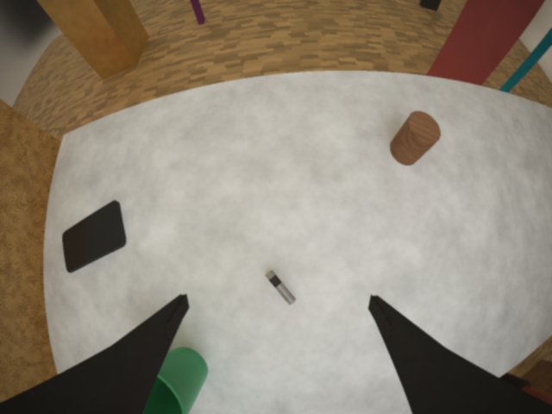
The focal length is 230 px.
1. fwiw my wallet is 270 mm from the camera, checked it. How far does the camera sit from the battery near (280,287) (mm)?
about 249 mm
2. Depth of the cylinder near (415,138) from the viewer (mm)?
about 230 mm
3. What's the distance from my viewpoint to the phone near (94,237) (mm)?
about 281 mm
